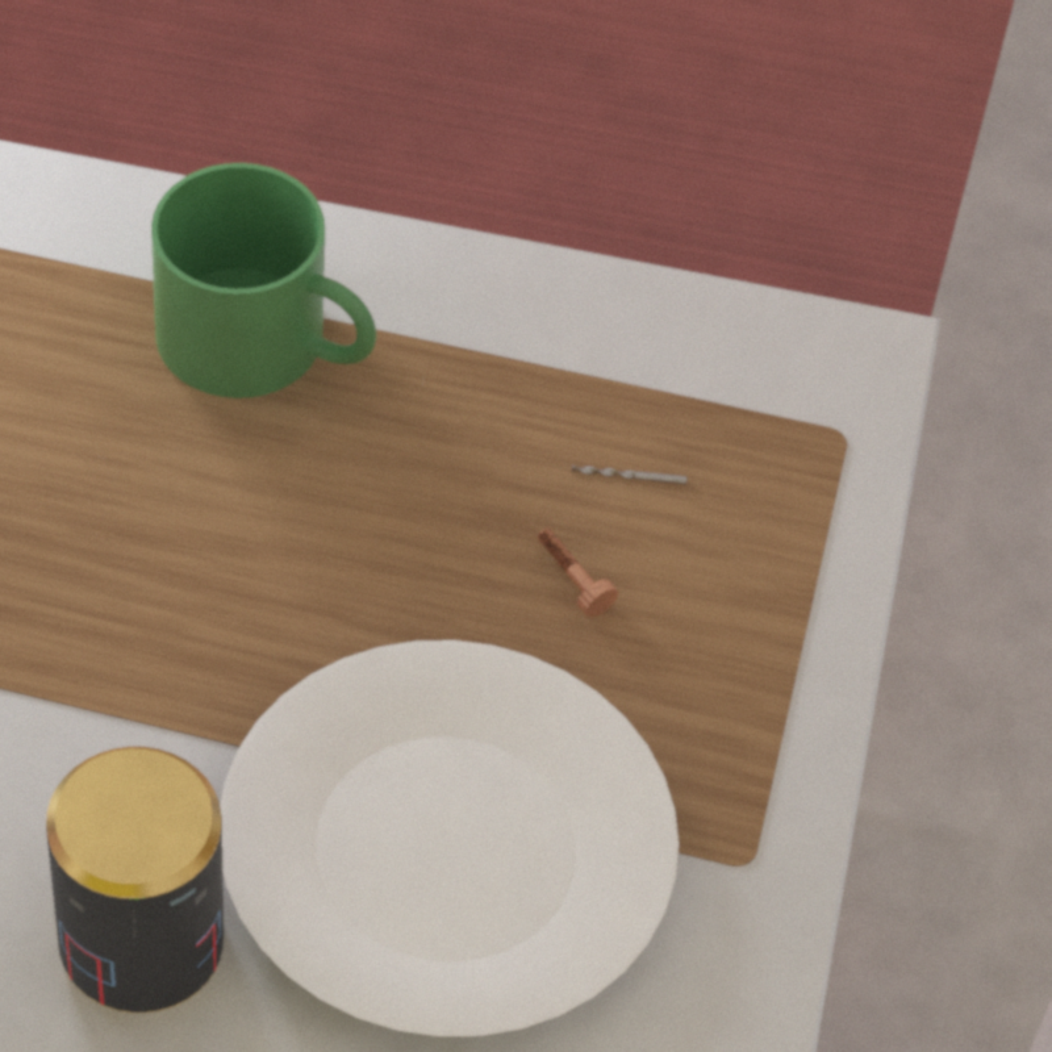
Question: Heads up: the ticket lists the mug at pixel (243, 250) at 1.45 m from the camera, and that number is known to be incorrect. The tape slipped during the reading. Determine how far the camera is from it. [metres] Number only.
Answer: 1.64

